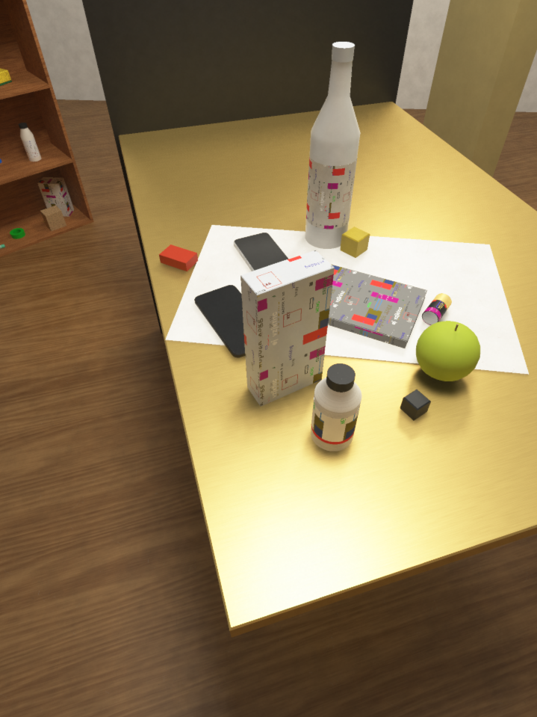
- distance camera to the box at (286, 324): 21.1 in
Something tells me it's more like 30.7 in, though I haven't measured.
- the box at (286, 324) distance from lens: 21.1 in
